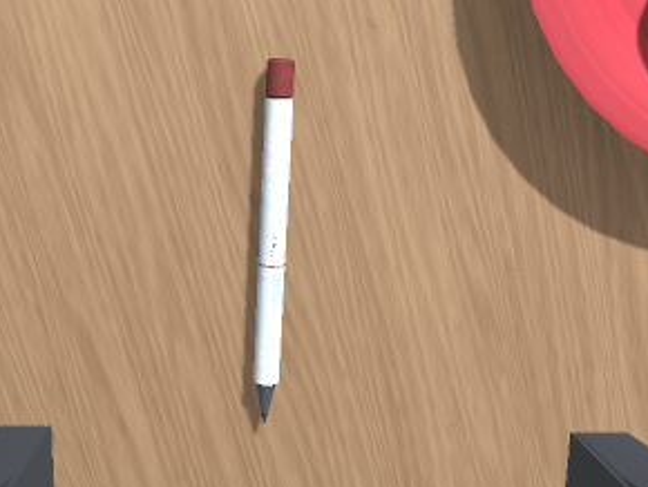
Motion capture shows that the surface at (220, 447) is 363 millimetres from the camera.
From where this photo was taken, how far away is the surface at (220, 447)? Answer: 363 millimetres.
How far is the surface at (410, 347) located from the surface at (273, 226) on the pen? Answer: 90 millimetres.
